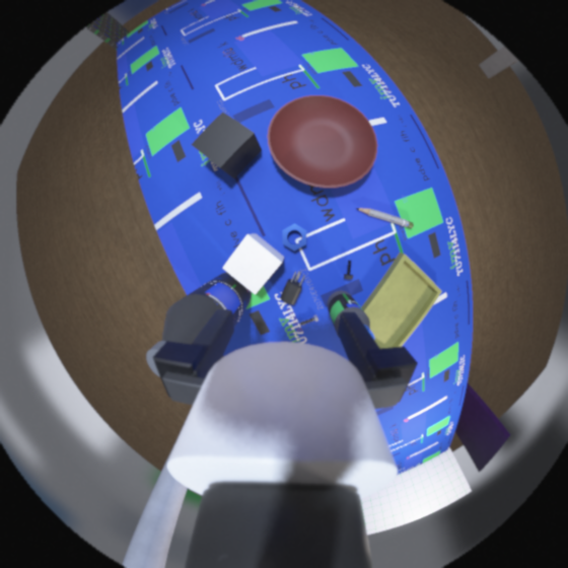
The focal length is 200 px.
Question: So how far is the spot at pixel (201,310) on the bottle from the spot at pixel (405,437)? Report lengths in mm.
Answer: 658

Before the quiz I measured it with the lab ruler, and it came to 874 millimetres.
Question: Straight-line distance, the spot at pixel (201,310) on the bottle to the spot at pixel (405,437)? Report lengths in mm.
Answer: 874

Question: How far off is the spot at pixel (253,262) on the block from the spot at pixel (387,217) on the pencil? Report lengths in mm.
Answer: 267

